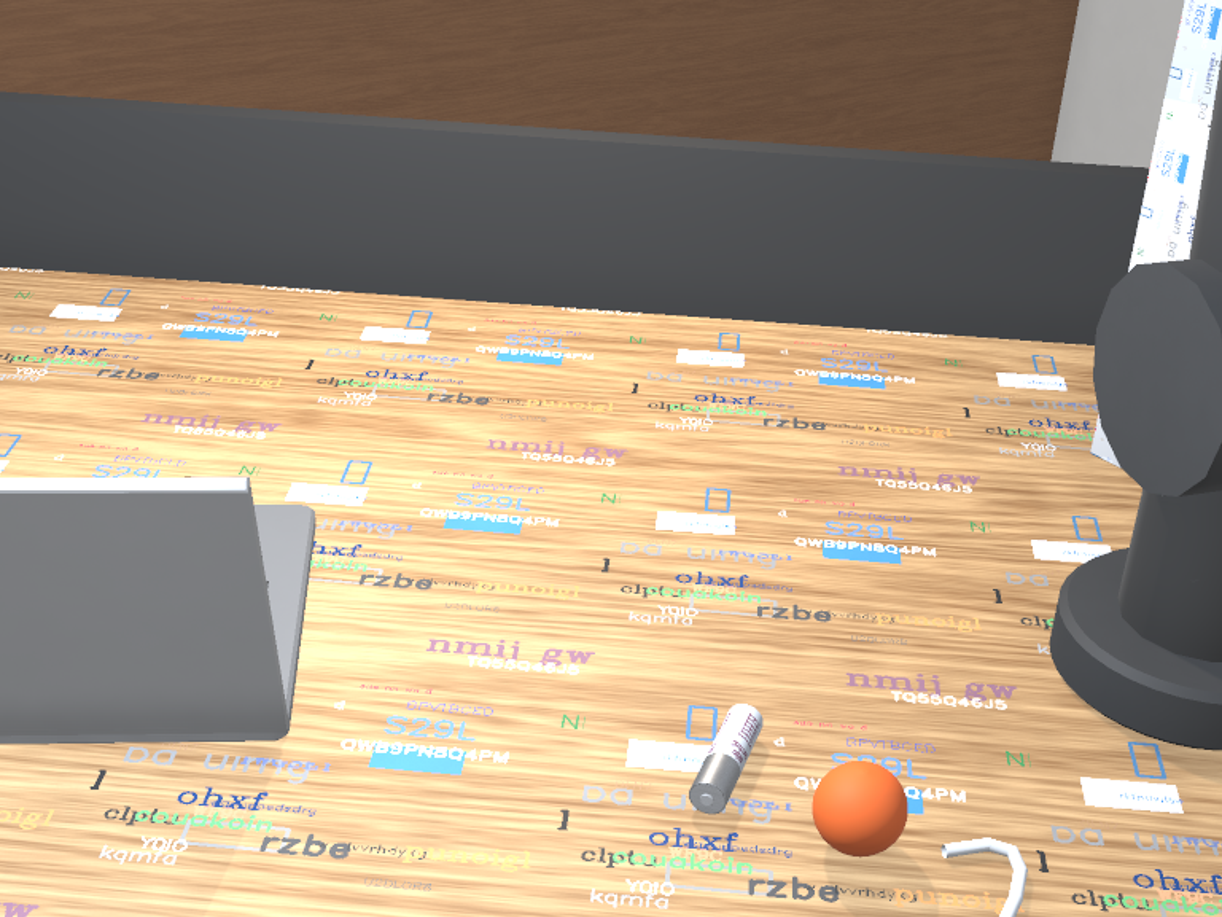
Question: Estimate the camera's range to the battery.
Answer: ~0.846 metres

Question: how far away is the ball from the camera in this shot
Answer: ~0.793 metres

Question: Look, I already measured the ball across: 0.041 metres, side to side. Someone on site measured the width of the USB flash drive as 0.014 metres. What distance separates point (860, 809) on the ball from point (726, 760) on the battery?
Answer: ~0.077 metres

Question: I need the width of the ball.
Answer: 0.041 metres

